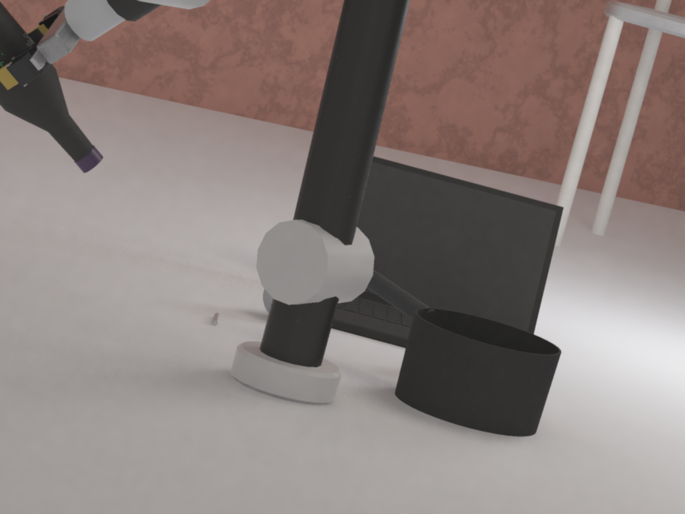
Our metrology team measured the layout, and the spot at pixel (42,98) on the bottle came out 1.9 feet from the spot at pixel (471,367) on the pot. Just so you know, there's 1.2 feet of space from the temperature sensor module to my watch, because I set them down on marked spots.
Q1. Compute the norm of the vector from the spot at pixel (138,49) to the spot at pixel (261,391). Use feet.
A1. 8.5 feet

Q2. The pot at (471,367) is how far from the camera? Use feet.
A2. 8.3 feet

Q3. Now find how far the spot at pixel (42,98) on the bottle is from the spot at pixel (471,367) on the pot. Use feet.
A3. 1.9 feet

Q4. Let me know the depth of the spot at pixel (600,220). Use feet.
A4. 15.3 feet

